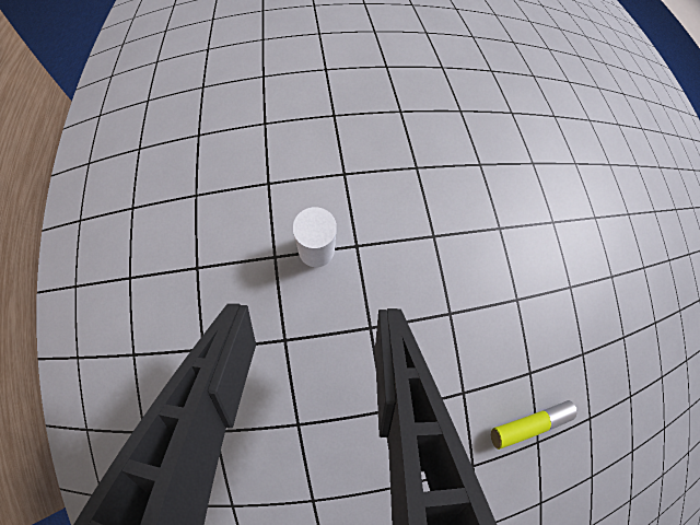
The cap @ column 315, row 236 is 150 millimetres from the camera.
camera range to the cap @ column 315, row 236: 150 millimetres
